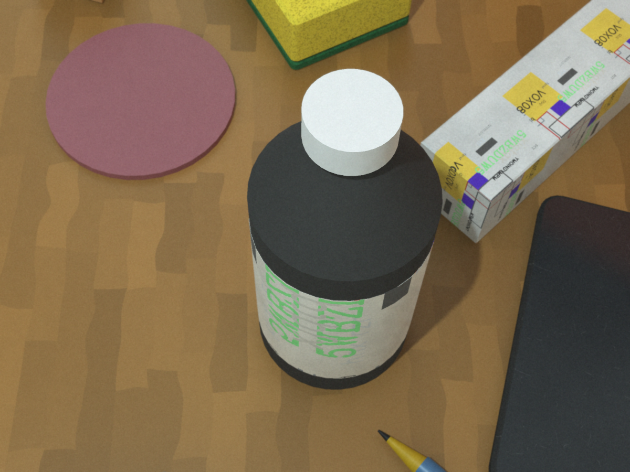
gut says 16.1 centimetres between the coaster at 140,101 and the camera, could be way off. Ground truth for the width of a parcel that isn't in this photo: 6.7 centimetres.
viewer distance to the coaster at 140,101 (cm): 45.6
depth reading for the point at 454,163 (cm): 39.9
